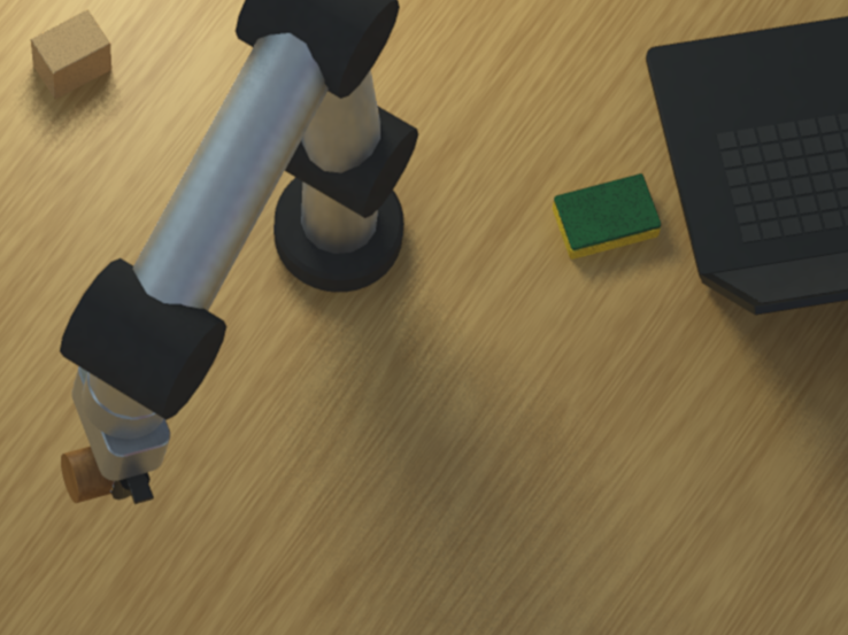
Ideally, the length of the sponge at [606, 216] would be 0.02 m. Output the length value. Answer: Around 0.09 m, longest side.
